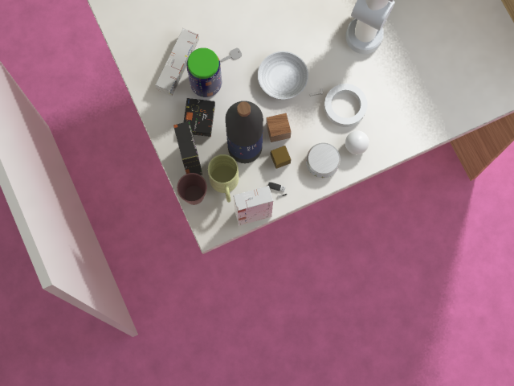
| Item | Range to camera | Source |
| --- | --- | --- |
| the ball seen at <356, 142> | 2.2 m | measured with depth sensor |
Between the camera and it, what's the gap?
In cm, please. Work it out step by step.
Distance ≈ 220.0 cm, as given
Answer: 220.0 cm
